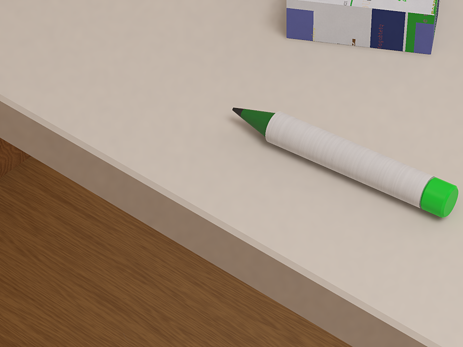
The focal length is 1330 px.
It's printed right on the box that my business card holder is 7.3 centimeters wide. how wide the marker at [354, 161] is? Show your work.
Depth: about 58.9 cm
Edge pixels: (337, 171), (350, 141)
Size in pixels = sqrt((350 - 337)^2 + (171 - 141)^2) = 33 px
Physical size = depth * size in pixels / focal length = 58.9 * 33 / 1330 = 1.5 cm
